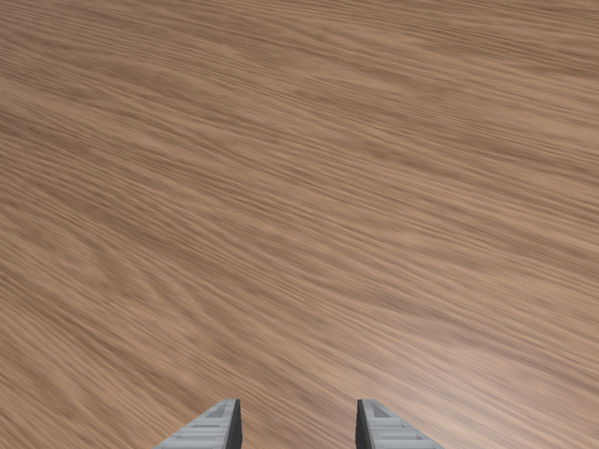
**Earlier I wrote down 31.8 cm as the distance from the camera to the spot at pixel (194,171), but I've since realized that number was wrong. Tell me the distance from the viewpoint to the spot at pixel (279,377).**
12.7 cm

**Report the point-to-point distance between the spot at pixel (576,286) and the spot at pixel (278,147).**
12.7 cm

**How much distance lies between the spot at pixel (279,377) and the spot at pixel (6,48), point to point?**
26.3 cm

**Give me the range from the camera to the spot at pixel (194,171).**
16.6 cm

